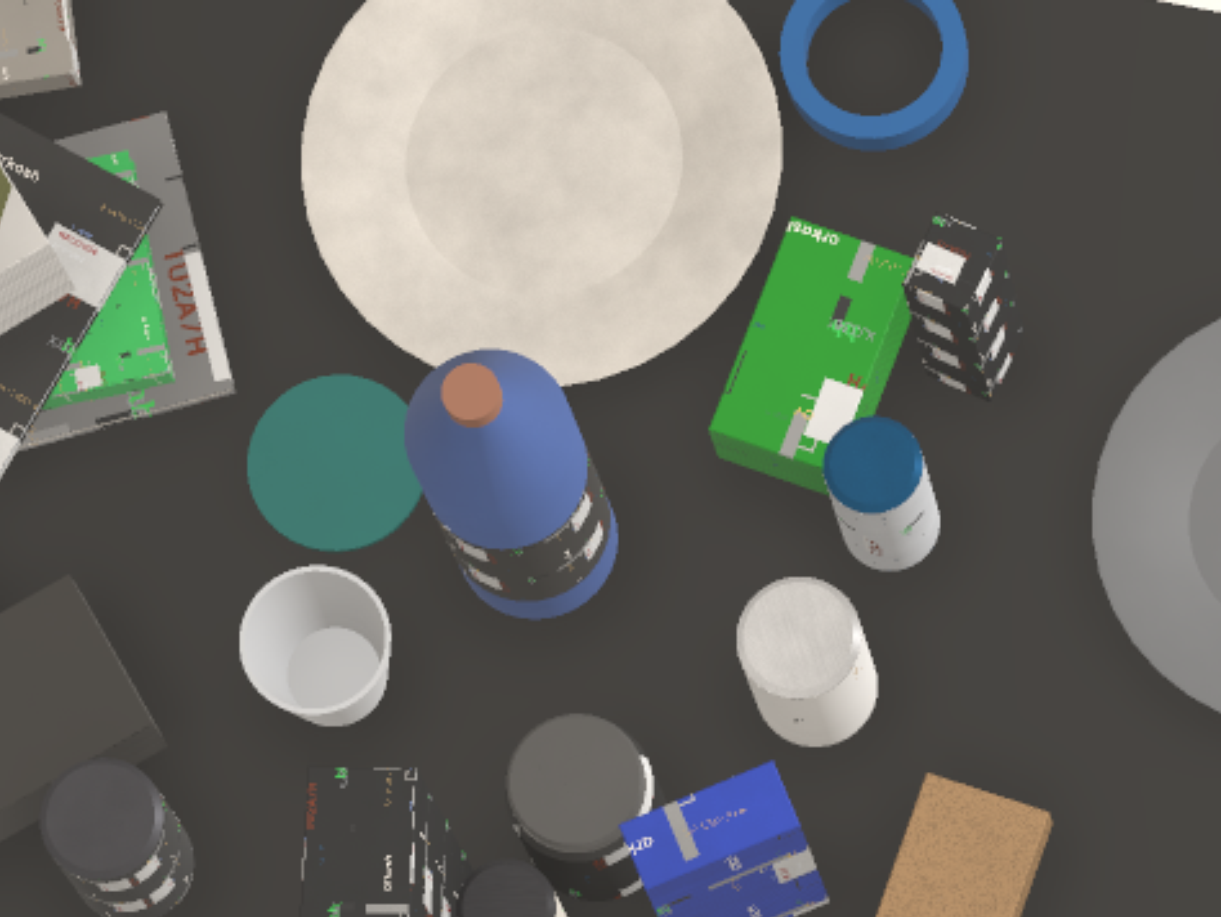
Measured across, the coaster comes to 0.3 feet.
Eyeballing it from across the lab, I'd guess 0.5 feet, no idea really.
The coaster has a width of 0.3 feet.
